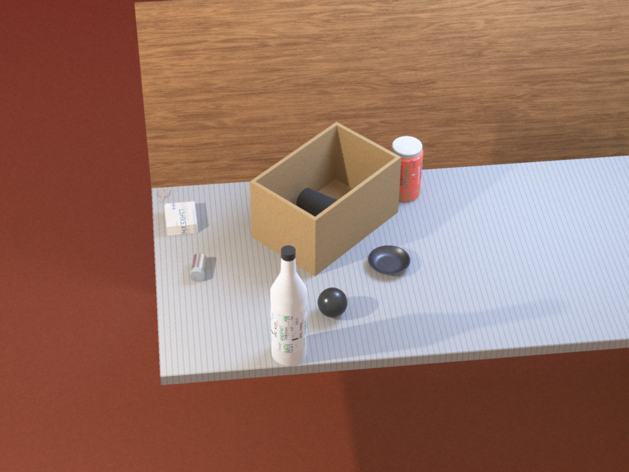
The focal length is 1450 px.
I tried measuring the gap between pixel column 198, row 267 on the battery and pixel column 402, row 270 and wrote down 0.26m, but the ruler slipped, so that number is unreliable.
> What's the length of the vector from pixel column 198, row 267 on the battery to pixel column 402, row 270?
approx. 0.46m
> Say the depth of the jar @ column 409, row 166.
approx. 3.42m
